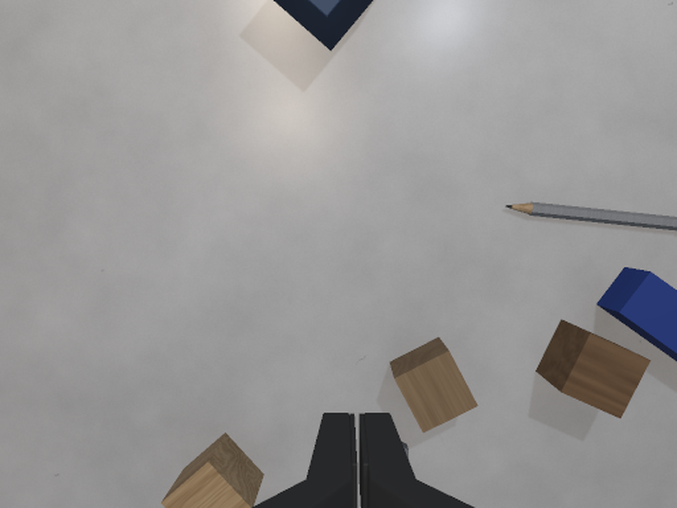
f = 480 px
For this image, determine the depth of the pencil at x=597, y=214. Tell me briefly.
Somewhere near 24.2 centimeters.
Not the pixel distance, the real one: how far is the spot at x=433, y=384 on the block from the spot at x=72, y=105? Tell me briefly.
Close to 23.3 centimeters.
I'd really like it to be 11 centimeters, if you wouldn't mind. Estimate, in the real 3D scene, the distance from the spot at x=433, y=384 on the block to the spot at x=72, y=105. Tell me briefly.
Around 23.3 centimeters, point to point.
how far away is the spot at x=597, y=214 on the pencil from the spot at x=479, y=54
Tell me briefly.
That's roughly 10.1 centimeters.
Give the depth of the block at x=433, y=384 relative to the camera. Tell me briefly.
Close to 23 centimeters.
